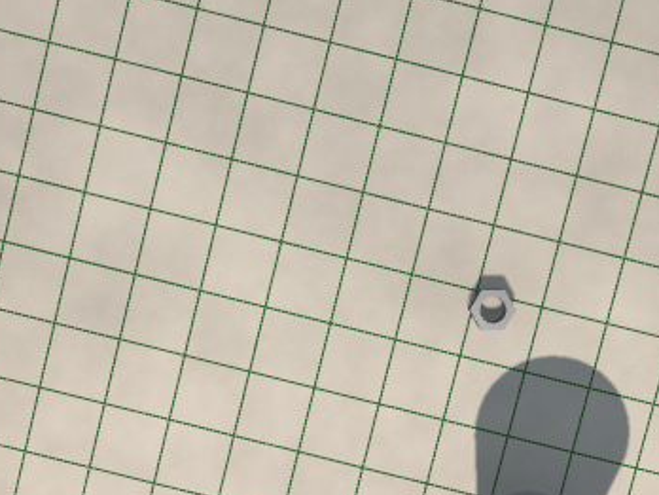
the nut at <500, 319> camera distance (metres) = 0.42
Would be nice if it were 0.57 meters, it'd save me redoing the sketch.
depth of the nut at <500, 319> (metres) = 0.42
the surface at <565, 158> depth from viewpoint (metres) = 0.43
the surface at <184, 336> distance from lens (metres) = 0.43
